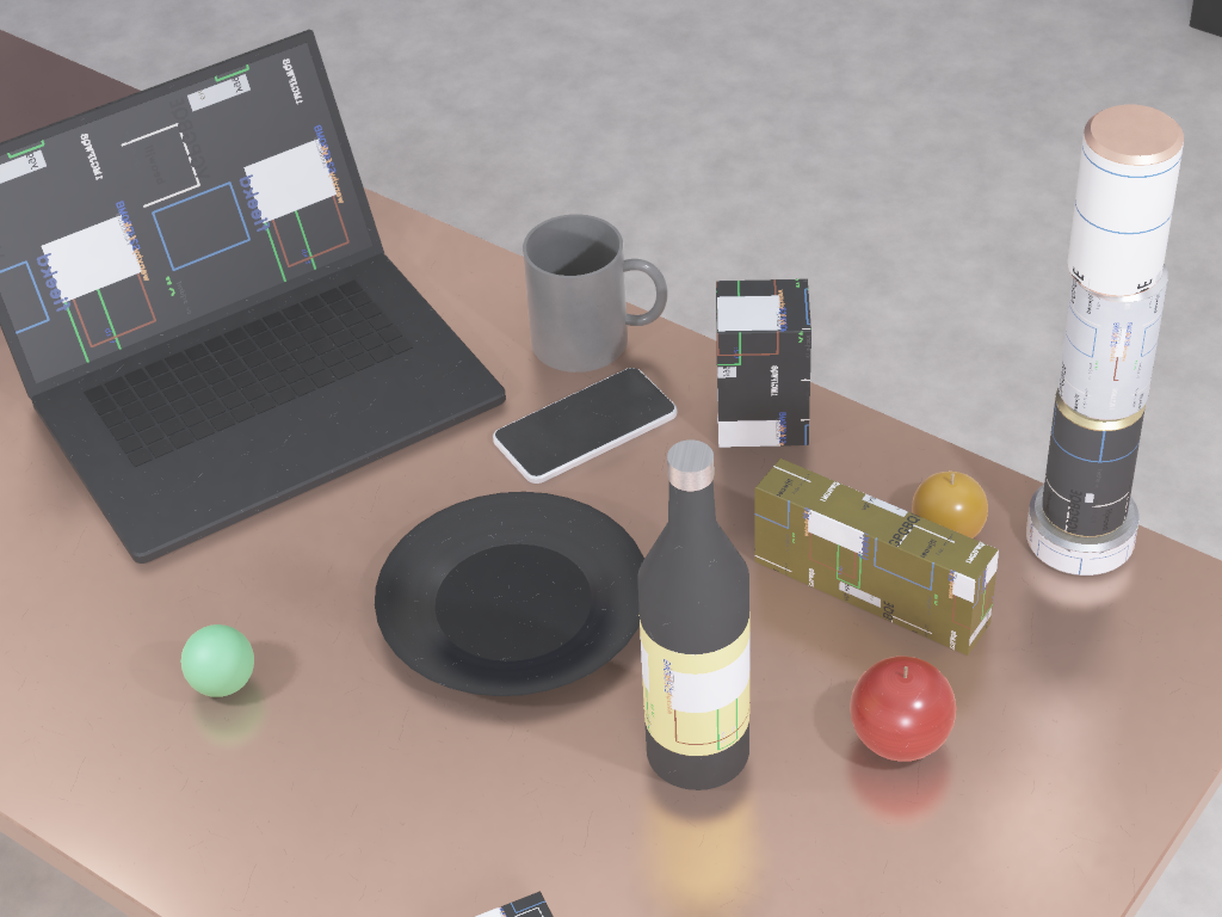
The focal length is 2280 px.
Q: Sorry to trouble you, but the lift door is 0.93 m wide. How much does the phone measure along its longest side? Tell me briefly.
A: It's about 0.15 m long.
